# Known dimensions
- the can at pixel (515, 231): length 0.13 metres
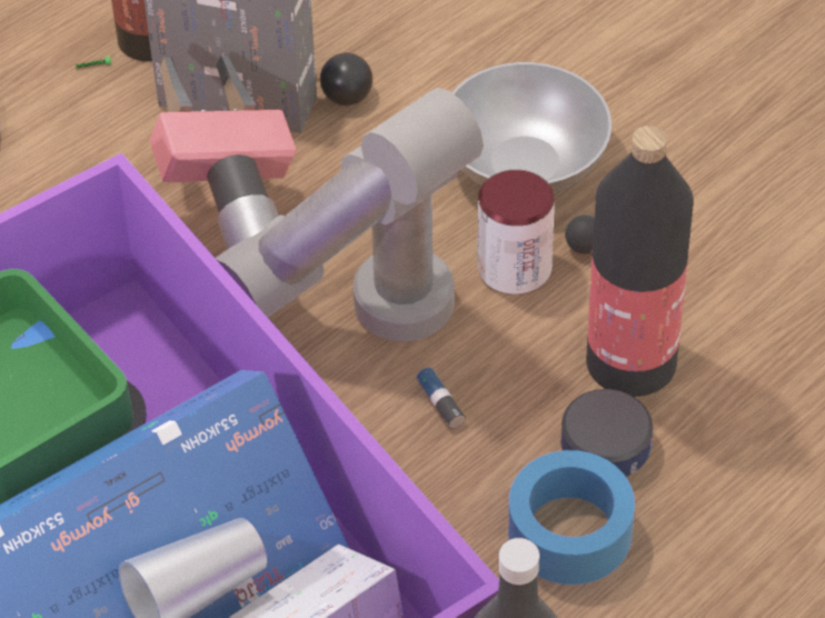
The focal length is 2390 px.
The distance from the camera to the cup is 2.03 metres.
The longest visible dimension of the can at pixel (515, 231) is 0.13 metres.
